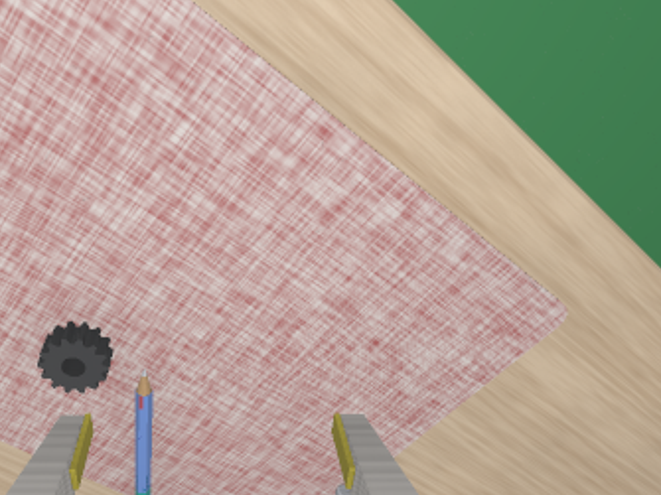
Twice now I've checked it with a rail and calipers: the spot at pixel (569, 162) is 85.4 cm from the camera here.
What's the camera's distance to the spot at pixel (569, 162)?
85.4 cm
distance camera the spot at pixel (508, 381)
Around 28 cm
